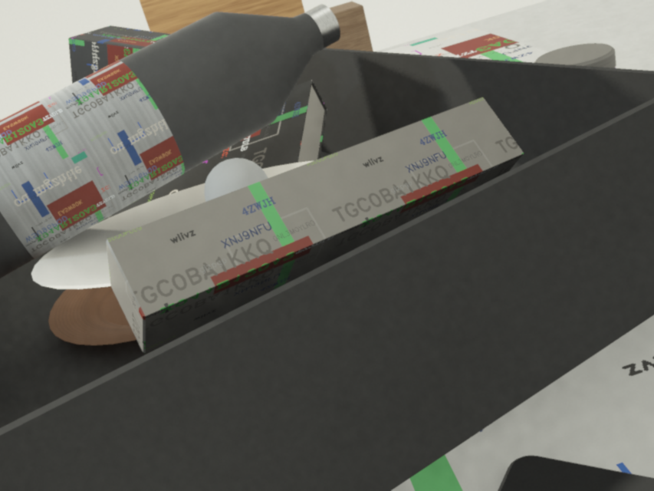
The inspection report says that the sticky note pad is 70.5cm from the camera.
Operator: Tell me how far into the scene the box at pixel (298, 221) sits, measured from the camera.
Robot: about 31.9cm
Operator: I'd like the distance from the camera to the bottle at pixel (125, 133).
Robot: about 46.3cm
